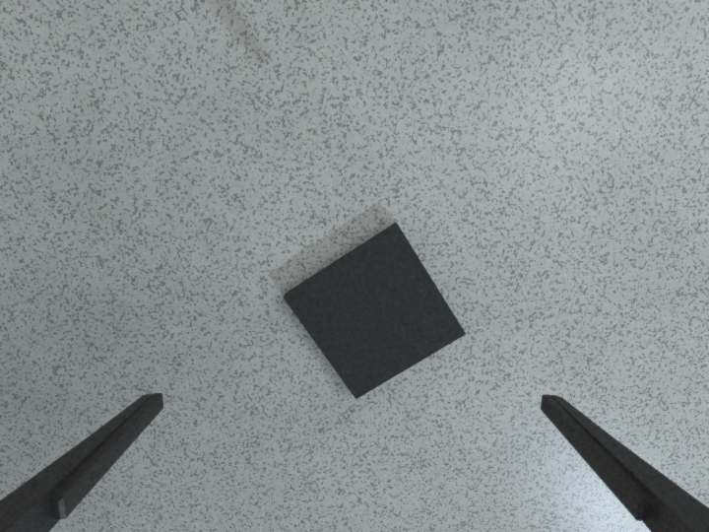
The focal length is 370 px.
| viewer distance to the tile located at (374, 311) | 17 centimetres |
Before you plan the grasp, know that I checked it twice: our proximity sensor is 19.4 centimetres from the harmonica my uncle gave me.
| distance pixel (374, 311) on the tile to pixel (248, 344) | 6.4 centimetres |
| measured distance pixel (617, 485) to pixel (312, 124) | 15.3 centimetres |
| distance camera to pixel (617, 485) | 6.8 centimetres |
